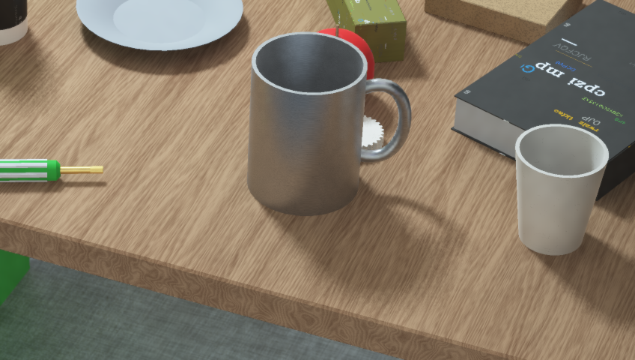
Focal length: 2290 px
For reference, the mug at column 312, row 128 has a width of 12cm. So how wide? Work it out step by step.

Physical size ≈ 12.0 cm (your figure)
So the width is 12.0 cm.
